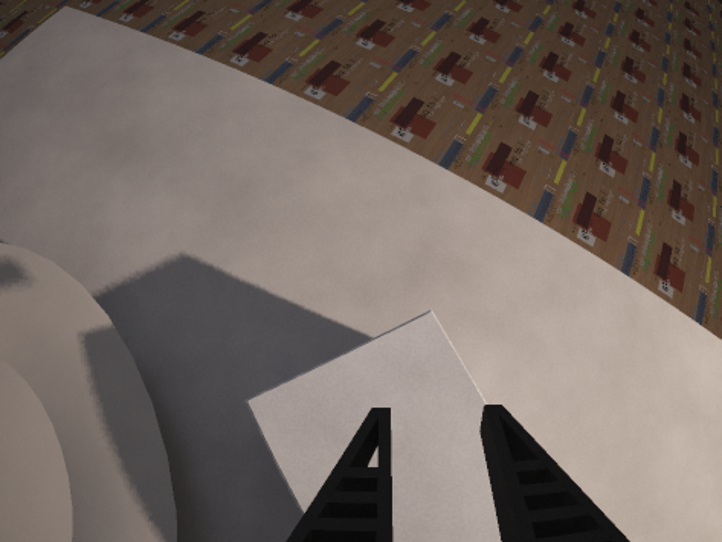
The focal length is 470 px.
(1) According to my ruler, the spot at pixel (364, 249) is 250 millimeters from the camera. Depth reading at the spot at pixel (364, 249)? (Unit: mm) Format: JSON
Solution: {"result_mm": 250}
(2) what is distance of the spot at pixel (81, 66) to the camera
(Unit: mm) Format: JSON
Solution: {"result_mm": 298}
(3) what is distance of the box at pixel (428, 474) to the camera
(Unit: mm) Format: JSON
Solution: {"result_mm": 147}
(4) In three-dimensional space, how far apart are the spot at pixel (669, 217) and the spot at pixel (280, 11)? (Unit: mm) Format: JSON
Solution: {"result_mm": 1831}
